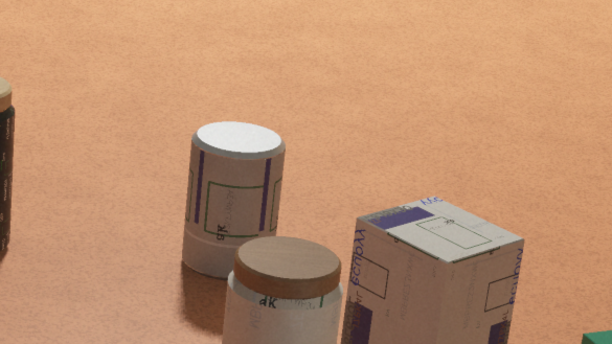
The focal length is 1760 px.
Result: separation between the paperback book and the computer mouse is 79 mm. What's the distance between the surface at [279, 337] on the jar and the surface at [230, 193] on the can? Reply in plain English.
From the surface at [279, 337] on the jar to the surface at [230, 193] on the can it is 247 mm.
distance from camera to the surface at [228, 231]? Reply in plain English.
Along the camera's viewing axis, the surface at [228, 231] is 1380 mm out.
